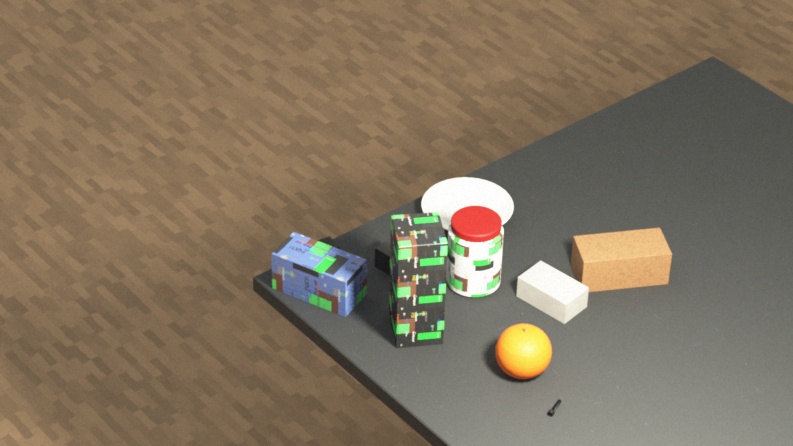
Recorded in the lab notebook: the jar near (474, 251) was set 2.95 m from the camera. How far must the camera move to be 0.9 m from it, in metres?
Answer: That would be 2.05 m.
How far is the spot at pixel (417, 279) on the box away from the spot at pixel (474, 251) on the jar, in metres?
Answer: 0.14 m
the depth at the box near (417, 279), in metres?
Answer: That's 2.84 m.
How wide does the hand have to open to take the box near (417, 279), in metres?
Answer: 0.08 m
